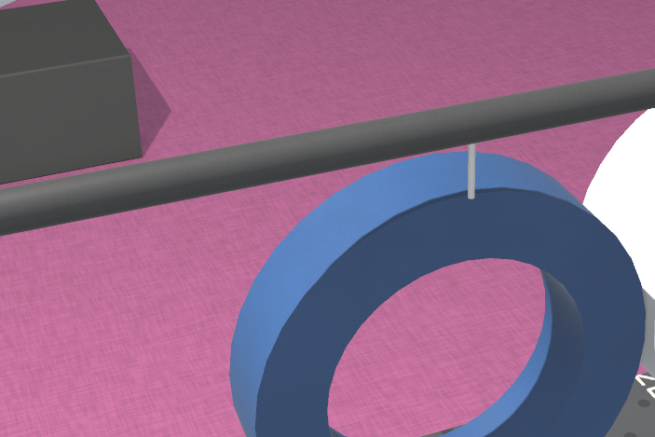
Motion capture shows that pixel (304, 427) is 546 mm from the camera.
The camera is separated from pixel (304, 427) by 546 mm.
